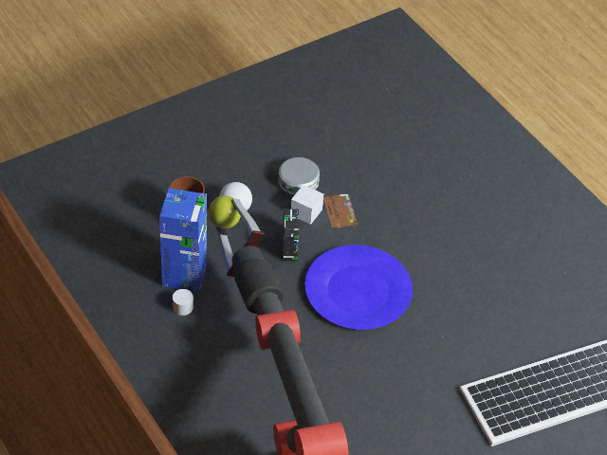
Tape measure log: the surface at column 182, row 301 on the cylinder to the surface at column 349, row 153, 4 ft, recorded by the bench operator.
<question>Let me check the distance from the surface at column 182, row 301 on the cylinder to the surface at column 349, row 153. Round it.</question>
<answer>It's 4 ft.</answer>
